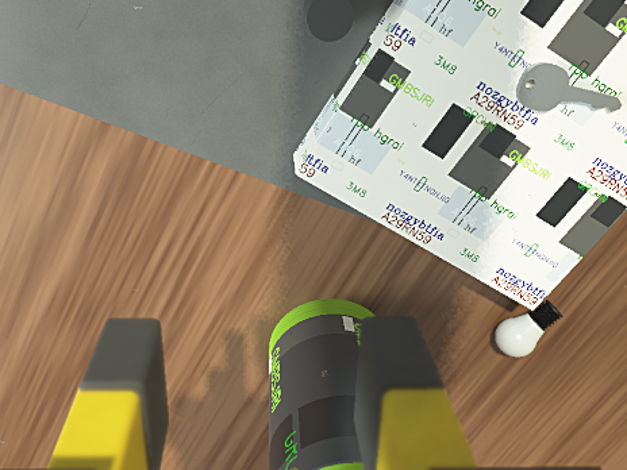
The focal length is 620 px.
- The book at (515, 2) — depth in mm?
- ~249 mm
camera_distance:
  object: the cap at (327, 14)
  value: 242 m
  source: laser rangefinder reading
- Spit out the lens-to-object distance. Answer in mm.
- That 242 m doesn't fit this picture. I'd estimate 242 mm.
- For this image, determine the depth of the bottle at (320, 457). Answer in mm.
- ~238 mm
